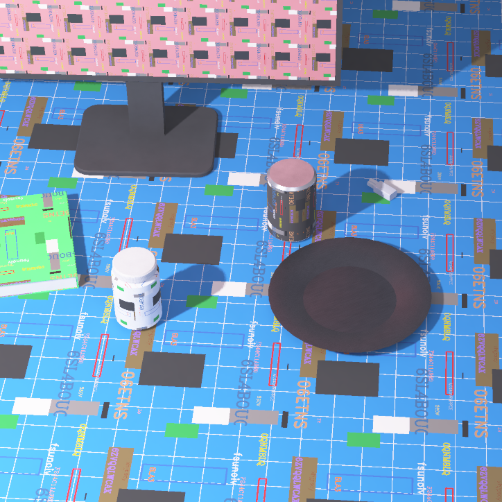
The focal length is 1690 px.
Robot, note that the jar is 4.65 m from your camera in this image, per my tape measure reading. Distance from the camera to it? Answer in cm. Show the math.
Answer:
Distance ≈ 465.0 cm (from the question)
Answer: 465.0 cm
